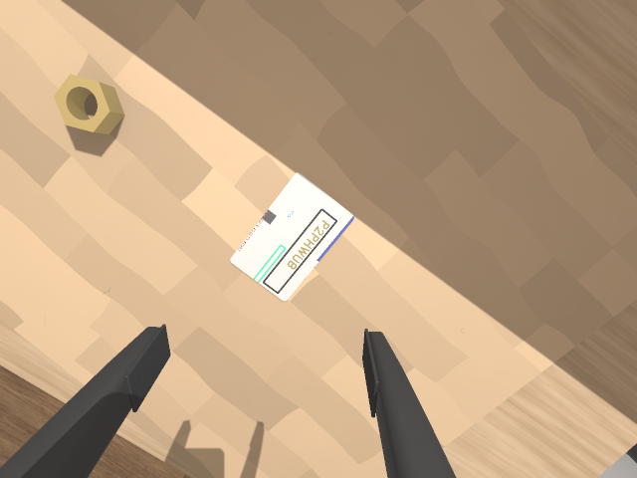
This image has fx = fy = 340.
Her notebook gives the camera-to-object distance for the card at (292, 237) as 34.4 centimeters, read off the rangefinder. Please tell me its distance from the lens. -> 34.4 centimeters
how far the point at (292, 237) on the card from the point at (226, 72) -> ~16.6 centimeters
